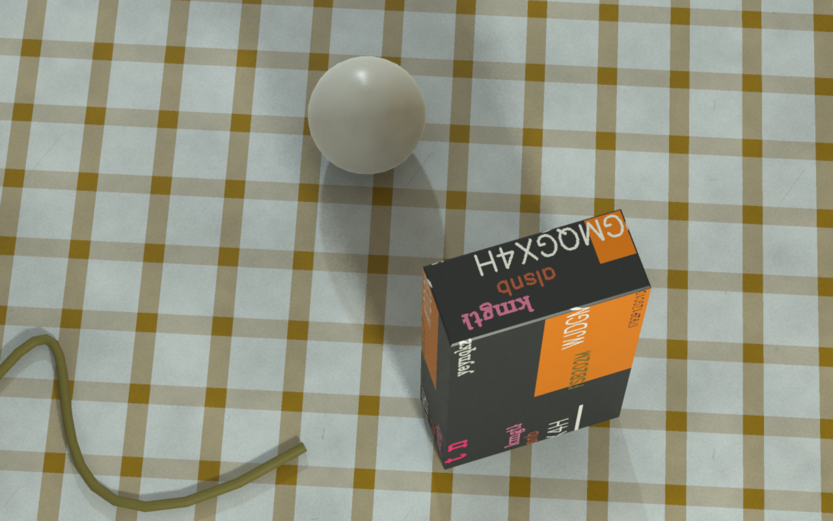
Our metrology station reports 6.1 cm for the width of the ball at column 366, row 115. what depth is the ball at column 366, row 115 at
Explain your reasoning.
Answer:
Real size = 6.1 cm (as stated)
Edge pixels: (308, 114), (425, 114)
Size in pixels = 425 - 308 = 117 px
Focal length ~ 2370 px
Depth = focal length * real size / size in pixels = 2370 * 6.1 / 117 = 123.6 cm
